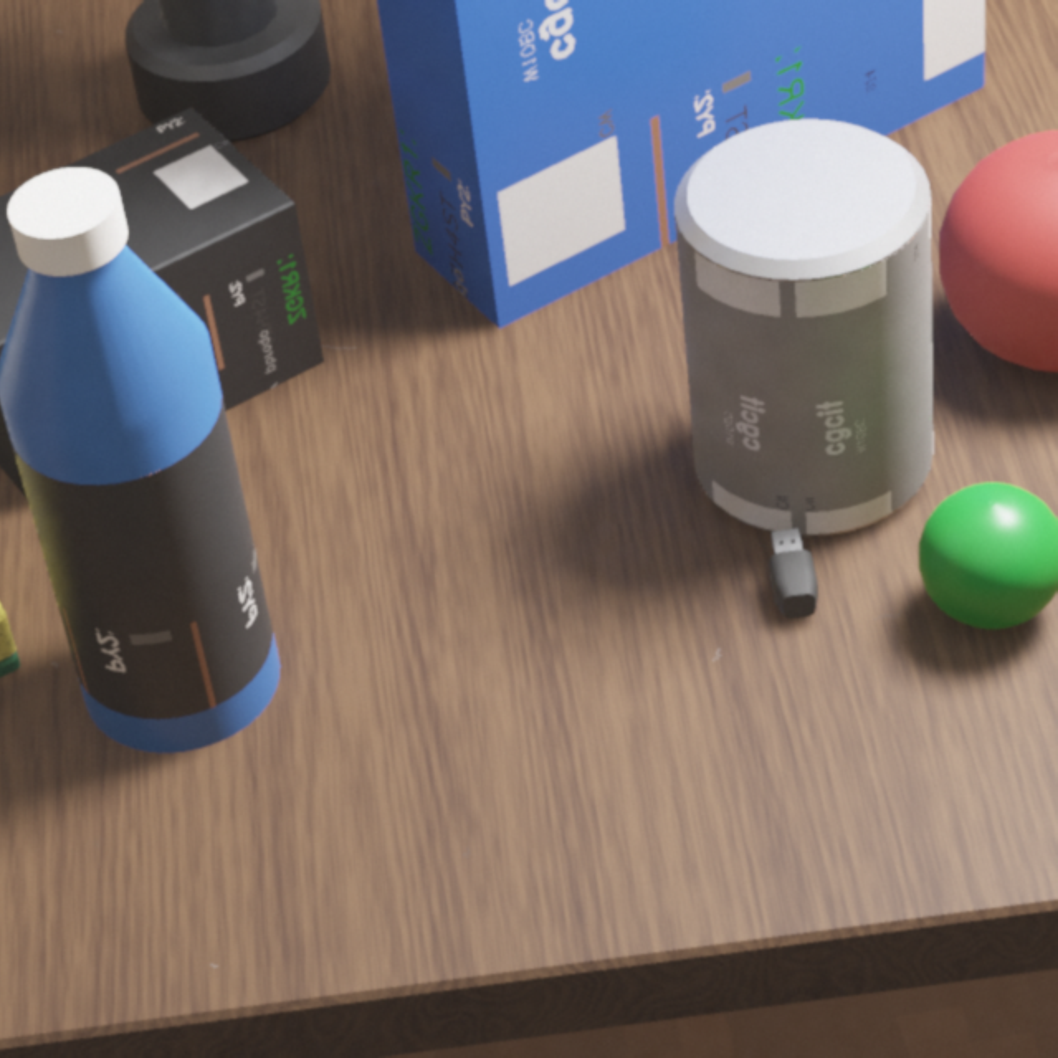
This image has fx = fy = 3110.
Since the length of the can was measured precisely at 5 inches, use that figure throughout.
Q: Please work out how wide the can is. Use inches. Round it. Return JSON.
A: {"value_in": 3}
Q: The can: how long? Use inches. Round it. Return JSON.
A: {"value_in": 5}
